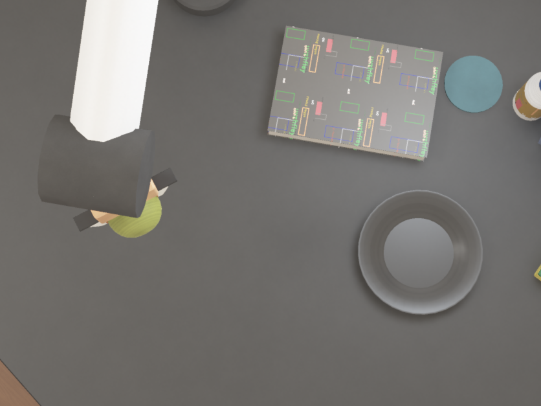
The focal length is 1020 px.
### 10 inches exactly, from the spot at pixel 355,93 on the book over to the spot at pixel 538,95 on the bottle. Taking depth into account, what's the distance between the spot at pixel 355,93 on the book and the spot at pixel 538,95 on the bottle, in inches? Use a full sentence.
The direct distance between the spot at pixel 355,93 on the book and the spot at pixel 538,95 on the bottle works out to 10 inches.

